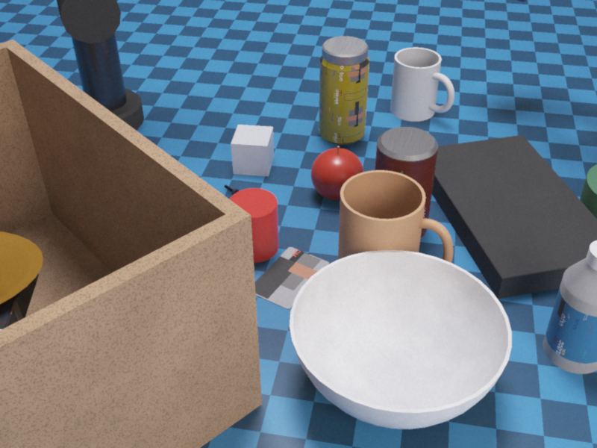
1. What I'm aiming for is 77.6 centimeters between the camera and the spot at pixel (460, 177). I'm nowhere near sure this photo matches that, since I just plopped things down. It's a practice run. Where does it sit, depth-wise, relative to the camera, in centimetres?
89.4 centimeters
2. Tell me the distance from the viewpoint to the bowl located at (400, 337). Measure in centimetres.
72.3 centimeters
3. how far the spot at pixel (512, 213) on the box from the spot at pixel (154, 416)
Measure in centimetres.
47.5 centimeters
